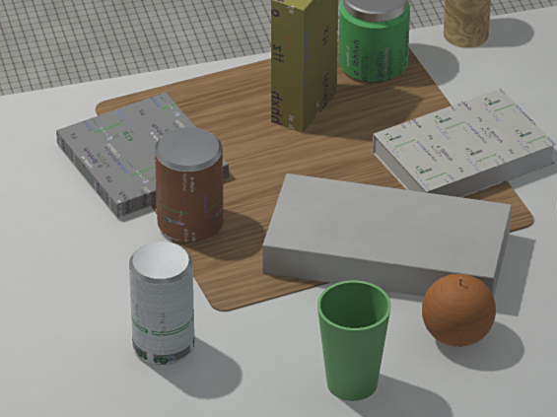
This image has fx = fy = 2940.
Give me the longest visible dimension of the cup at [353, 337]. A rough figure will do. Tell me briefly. 12 centimeters.
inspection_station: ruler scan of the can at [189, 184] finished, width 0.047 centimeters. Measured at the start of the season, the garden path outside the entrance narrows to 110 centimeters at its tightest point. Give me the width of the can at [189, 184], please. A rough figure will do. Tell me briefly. About 7 centimeters, going by the photo. Is 0.047 centimeters a typo?
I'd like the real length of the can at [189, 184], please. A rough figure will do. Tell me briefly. Roughly 13 centimeters at its longest.
